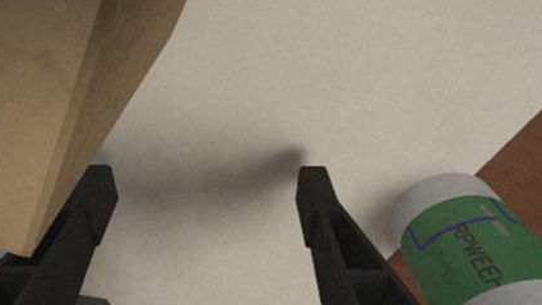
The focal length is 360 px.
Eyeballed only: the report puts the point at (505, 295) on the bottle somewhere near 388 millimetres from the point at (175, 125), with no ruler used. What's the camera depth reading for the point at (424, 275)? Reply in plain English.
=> The depth of the point at (424, 275) is 135 millimetres.
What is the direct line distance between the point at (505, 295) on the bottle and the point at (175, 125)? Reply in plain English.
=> Going straight from the point at (505, 295) on the bottle to the point at (175, 125) covers 119 millimetres.
